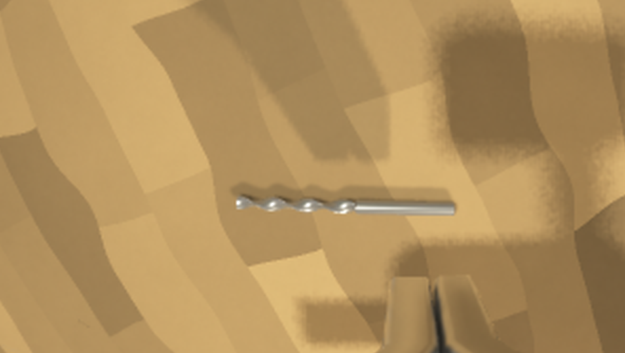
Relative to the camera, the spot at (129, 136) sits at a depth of 14.2 centimetres.
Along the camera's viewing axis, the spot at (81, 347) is 17.8 centimetres out.
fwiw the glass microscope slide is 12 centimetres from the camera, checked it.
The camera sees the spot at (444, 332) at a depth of 9.3 centimetres.
